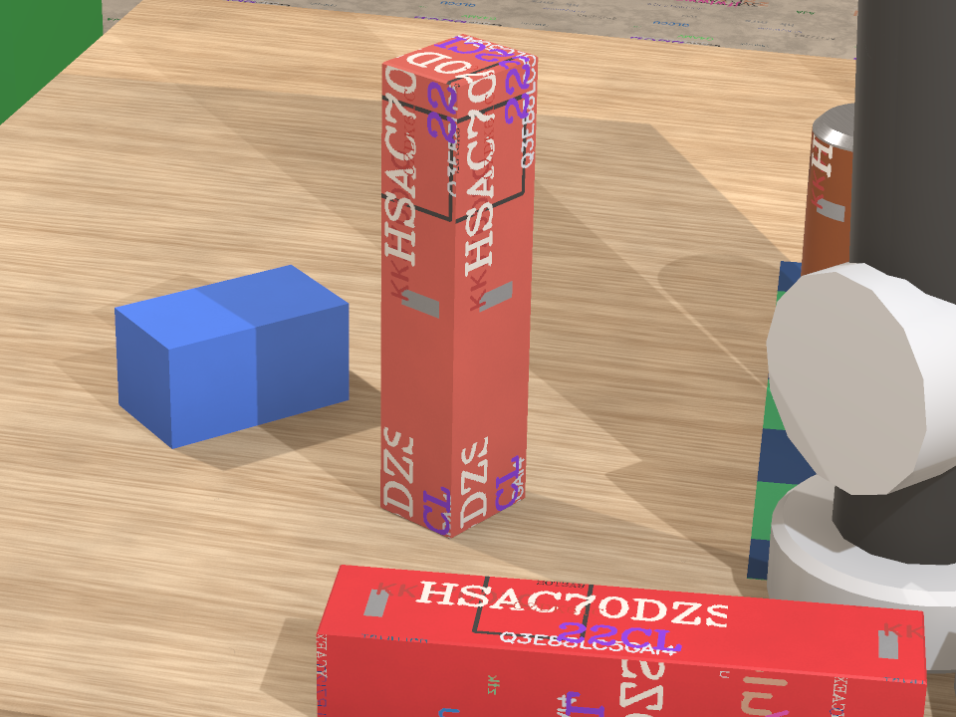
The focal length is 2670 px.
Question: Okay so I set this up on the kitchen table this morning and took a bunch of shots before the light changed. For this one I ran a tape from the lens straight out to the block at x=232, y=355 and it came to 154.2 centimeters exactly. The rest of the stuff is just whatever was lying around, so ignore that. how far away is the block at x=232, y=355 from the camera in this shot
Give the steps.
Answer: Distance = 154.2 cm (your figure)
So the depth is 154.2 cm.
